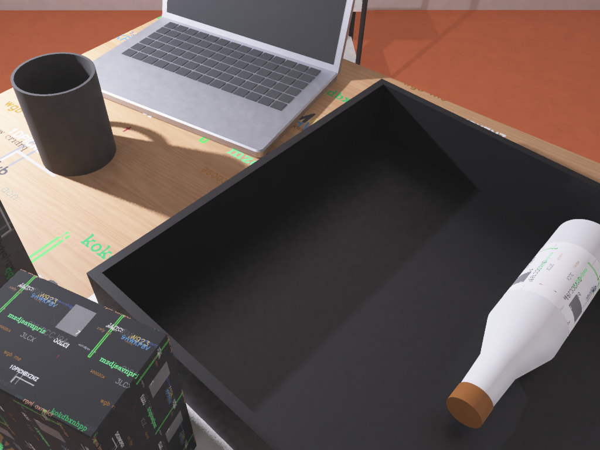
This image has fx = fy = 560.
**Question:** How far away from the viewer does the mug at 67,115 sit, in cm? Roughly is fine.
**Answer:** 58

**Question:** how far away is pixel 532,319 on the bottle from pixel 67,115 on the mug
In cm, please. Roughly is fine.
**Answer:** 49

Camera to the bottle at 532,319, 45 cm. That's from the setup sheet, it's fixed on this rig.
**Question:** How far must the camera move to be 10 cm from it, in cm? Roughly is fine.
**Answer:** 35

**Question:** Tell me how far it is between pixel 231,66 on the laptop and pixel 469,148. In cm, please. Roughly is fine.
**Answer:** 36

